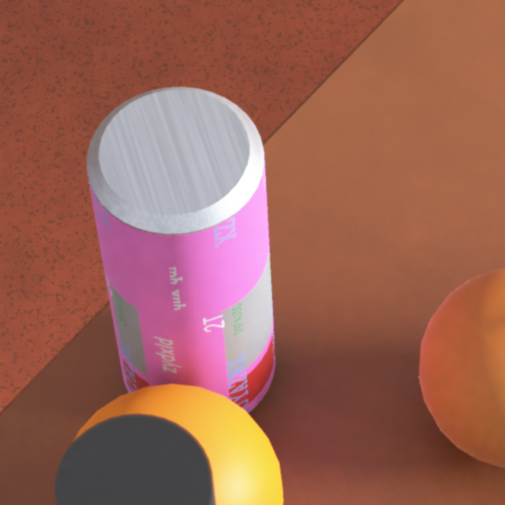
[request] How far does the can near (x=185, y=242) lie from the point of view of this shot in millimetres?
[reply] 661 mm
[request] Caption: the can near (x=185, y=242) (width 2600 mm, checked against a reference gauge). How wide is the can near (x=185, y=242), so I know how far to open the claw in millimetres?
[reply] Roughly 52 mm. The 2600 mm figure must have the wrong number or unit.
